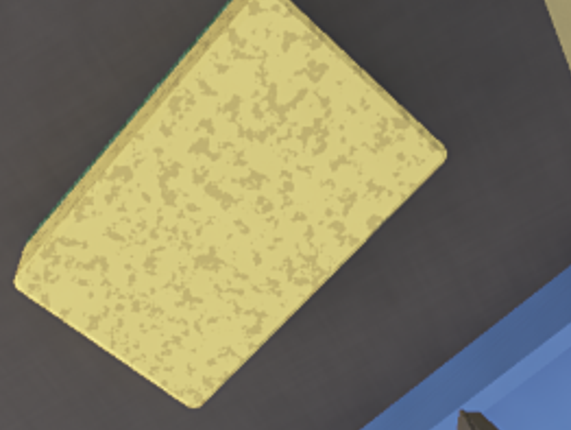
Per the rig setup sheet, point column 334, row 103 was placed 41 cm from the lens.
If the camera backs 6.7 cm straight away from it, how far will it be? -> 47.7 cm
